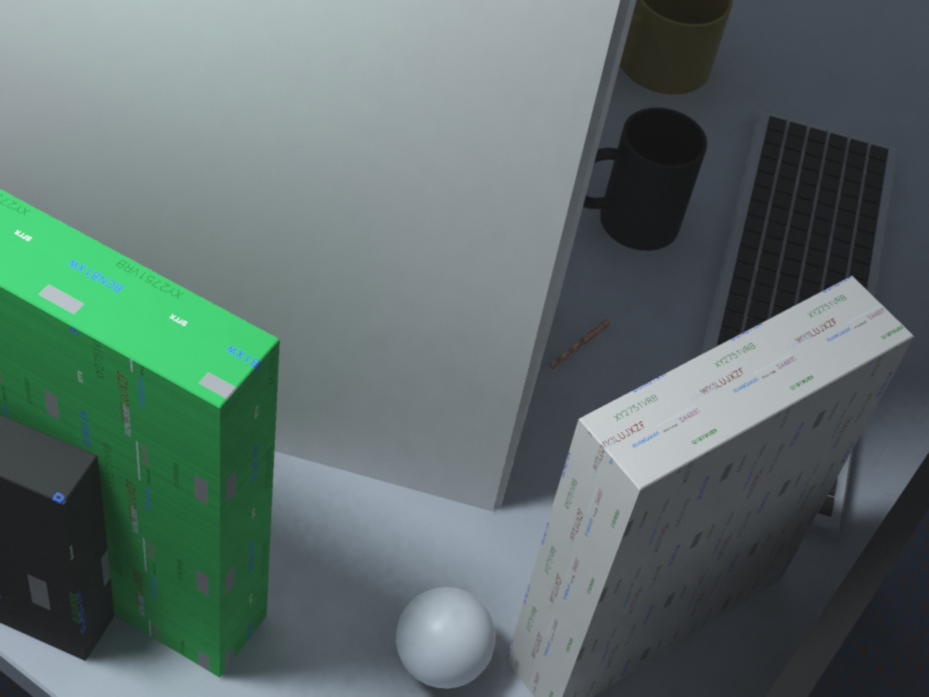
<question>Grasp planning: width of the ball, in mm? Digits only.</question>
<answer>65</answer>
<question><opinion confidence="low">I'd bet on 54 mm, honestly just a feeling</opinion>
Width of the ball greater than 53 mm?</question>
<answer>yes</answer>
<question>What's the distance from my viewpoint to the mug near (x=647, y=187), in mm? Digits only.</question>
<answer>1294</answer>
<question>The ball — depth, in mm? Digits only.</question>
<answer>1030</answer>
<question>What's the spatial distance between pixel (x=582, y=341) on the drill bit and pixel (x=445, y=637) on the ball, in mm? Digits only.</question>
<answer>328</answer>
